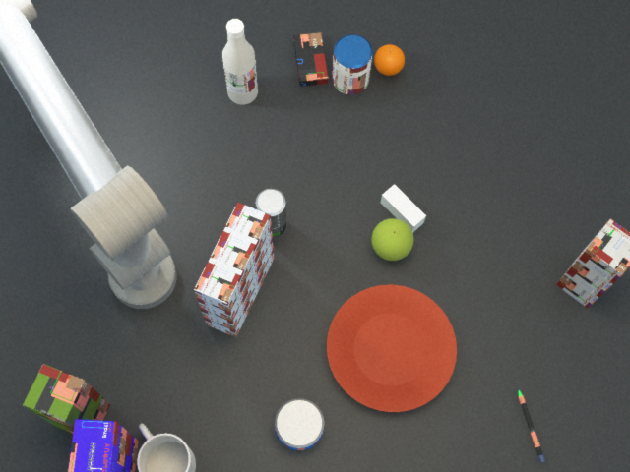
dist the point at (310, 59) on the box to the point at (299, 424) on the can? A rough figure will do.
The distance is about 0.7 metres.

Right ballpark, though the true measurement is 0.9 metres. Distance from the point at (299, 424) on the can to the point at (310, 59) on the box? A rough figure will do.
It comes to 0.9 metres.

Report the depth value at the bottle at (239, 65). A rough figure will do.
2.1 metres from the camera.

